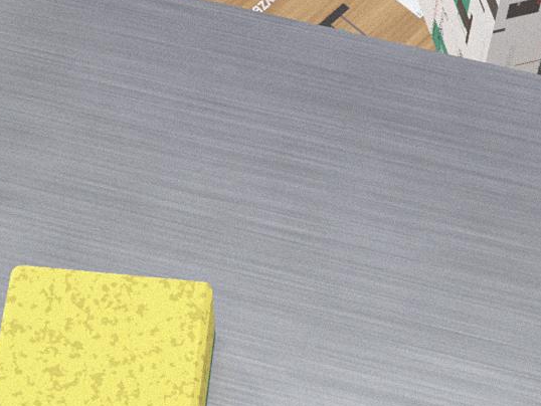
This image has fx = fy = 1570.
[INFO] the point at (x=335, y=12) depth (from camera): 0.959 m
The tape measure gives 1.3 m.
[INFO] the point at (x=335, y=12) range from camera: 1.3 m
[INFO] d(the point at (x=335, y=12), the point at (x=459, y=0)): 0.15 m
